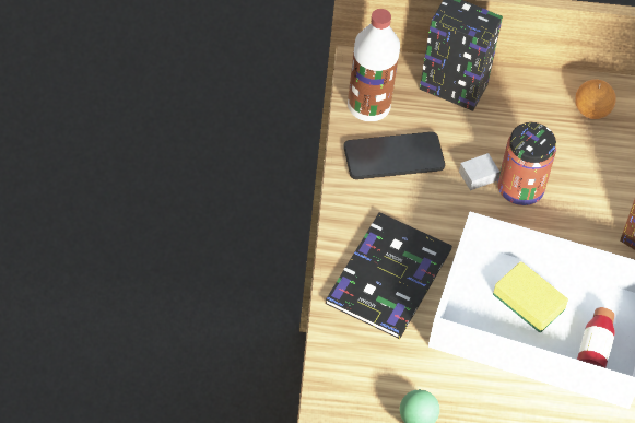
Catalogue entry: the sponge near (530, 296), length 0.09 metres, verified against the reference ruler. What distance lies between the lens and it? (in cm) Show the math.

Real size = 9.0 cm (given)
Edge pixels: (504, 275), (556, 317)
Size in the image = sqrt((556 - 504)^2 + (317 - 275)^2) = 67 px
Focal length: about 1890 px
Distance from the camera = focal length * real size / size in the image = 1890 * 9.0 / 67 = 253.9 cm
